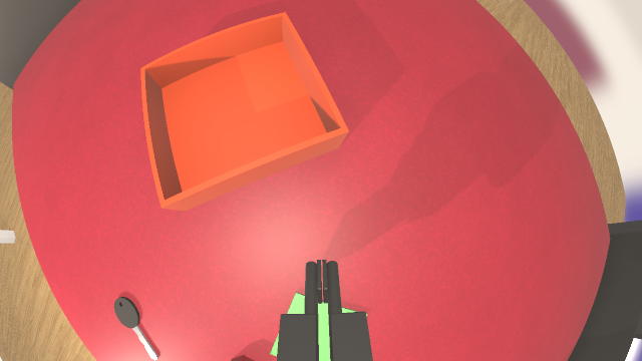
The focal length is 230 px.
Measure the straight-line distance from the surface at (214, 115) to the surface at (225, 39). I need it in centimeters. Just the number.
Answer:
6
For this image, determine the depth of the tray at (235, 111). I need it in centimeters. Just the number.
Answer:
15.7
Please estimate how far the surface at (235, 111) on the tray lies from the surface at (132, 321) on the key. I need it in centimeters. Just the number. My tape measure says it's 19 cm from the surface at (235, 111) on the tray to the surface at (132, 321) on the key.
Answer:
19
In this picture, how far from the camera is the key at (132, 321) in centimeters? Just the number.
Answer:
11.8
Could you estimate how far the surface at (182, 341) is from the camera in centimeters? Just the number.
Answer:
12.5
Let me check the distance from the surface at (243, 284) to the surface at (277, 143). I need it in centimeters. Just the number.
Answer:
10
